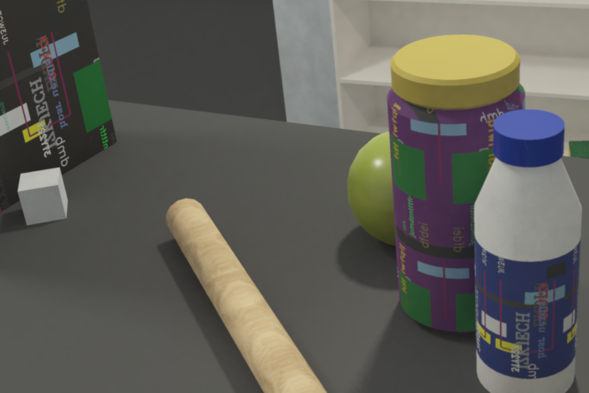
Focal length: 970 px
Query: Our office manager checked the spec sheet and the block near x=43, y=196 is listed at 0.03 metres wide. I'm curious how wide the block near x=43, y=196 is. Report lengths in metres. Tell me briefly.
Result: The width of the block near x=43, y=196 is 0.03 metres.
